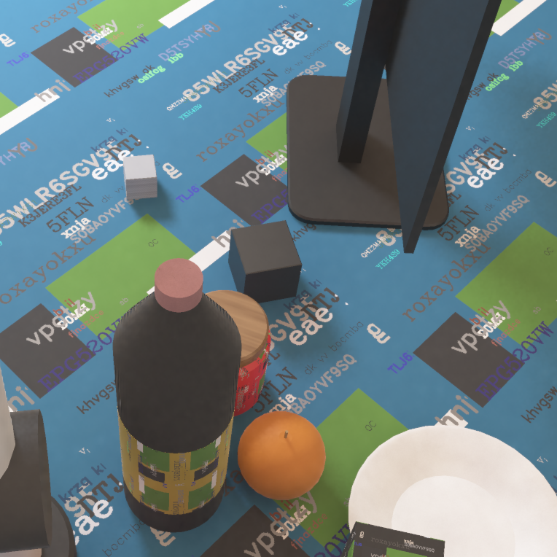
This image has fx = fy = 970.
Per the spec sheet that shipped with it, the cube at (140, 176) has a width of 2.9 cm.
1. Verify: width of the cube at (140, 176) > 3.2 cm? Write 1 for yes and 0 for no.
0
